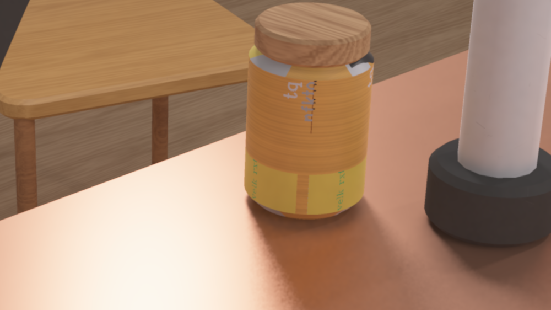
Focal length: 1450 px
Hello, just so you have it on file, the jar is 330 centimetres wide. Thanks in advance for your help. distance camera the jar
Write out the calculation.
330 centimetres can't be right, so I'll go by the picture.
Real span ≈ 6.5 cm
Endpoints: (247, 107), (369, 114)
Span in pixels = √((369 − 247)² + (114 − 107)²) = 122 px
Distance from the camera = focal length × real span / span in pixels = 1450 × 6.5 / 122 = 77.3 cm
